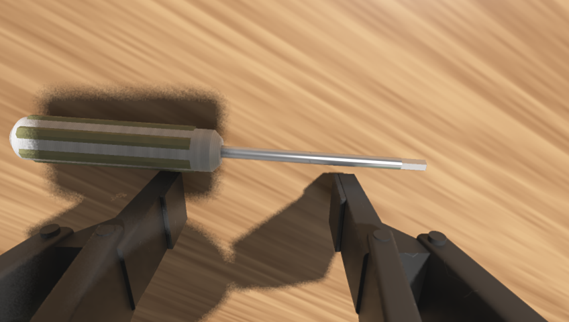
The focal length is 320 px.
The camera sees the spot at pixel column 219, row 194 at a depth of 14 cm.
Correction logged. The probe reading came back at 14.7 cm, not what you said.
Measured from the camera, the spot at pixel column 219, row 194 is 14.7 cm away.
